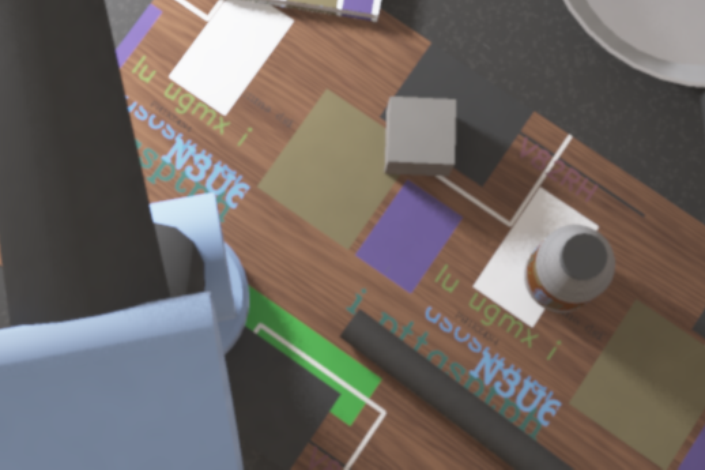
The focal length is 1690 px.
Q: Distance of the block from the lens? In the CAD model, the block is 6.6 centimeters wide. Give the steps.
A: Actual size = 6.6 cm (your figure)
Opposite edges: (387, 135), (453, 137)
Size in the image = √((453 - 387)² + (137 - 135)²) = 66 px
Depth = focal length · actual size / size in the image = 1690 · 6.6 / 66 = 169.0 cm
